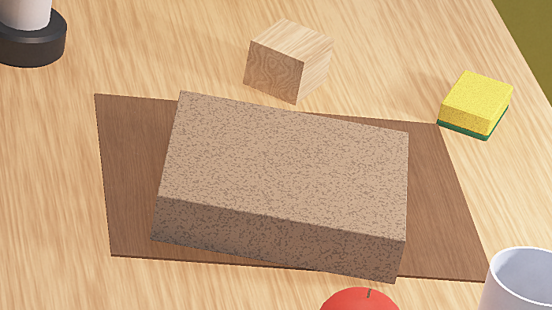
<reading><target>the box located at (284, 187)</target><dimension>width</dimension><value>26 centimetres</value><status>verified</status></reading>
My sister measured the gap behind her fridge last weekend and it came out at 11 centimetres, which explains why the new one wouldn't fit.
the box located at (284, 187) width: 26 centimetres
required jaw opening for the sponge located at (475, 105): 7 centimetres
